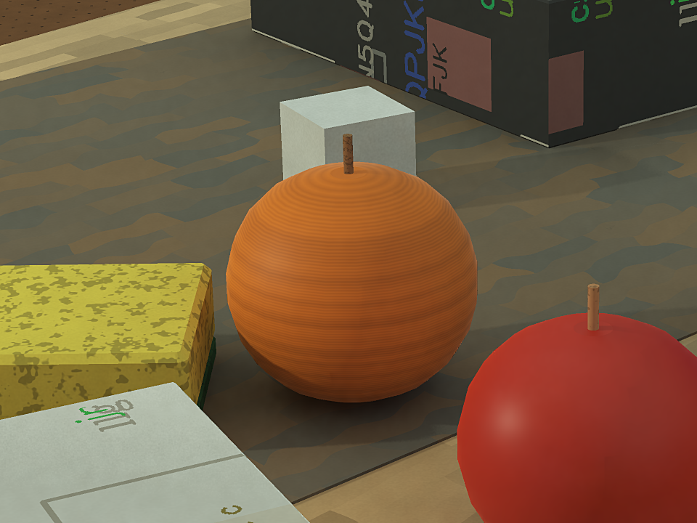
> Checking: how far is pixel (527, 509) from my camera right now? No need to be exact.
49 cm.
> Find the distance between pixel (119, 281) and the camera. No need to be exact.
61 cm.
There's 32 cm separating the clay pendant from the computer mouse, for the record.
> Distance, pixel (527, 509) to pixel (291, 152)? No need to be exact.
27 cm.
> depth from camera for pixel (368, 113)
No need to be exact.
72 cm.
